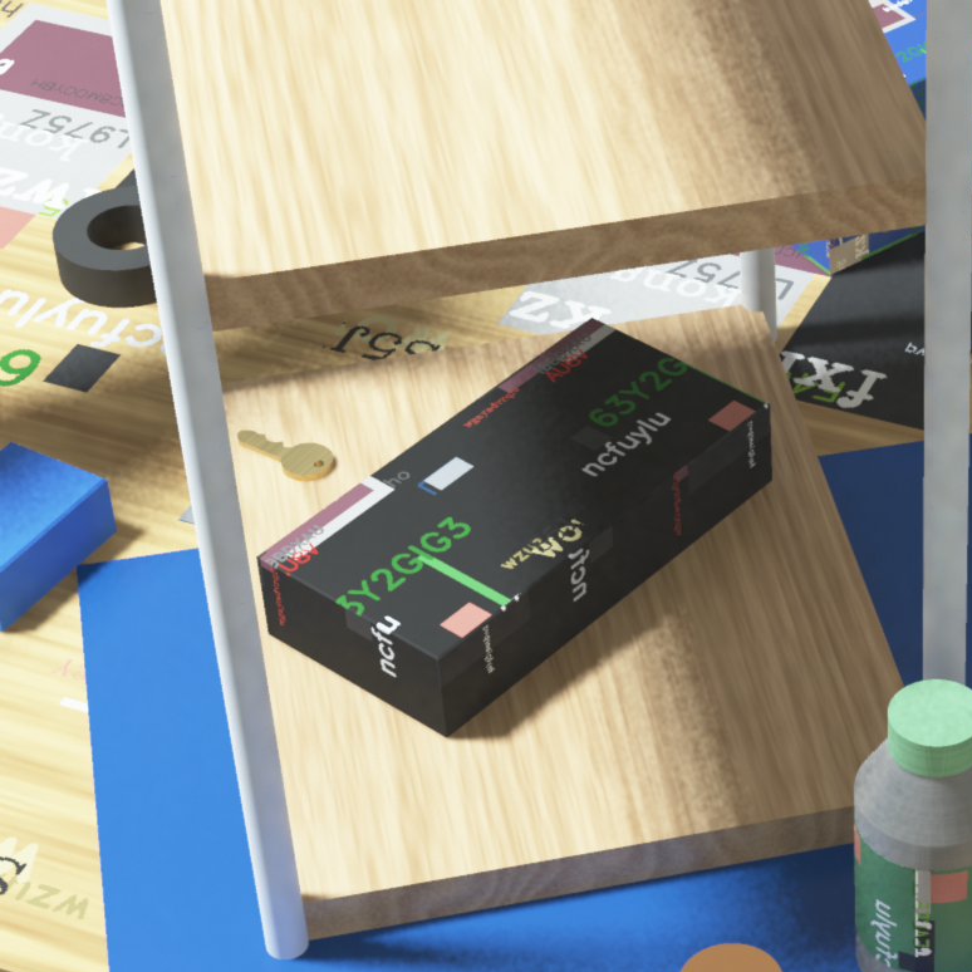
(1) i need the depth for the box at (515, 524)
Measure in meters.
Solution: roughly 1.23 m
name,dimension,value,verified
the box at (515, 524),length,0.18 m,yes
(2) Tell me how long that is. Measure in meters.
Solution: 0.18 m
